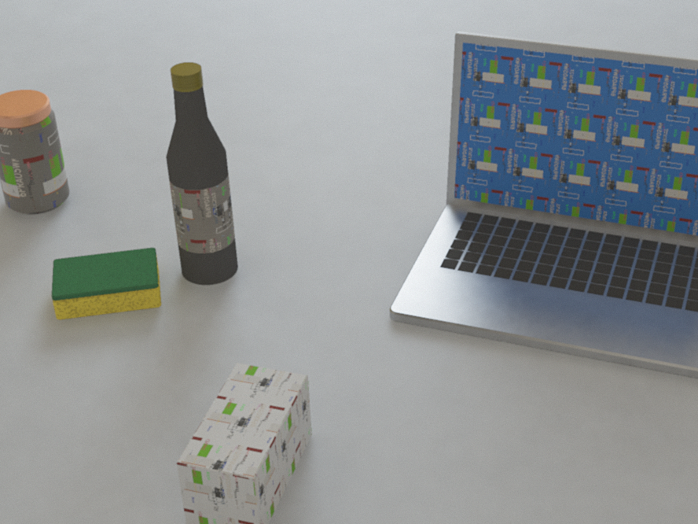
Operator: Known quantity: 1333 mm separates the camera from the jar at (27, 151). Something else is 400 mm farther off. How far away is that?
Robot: 1733 mm
